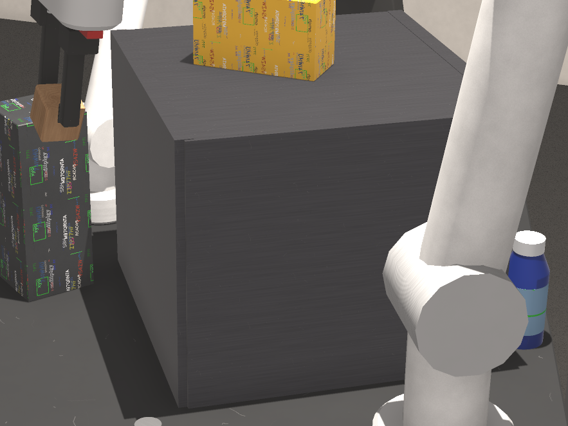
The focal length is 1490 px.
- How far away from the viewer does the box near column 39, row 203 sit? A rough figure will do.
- 58 inches.
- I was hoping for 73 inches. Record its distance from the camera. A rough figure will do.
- 58 inches.
